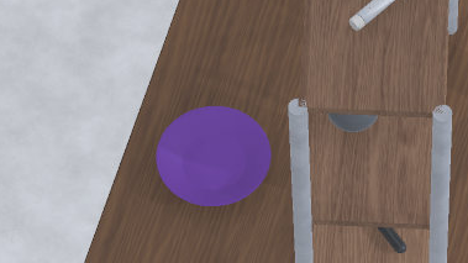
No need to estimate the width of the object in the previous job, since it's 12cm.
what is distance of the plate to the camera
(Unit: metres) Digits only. 4.41
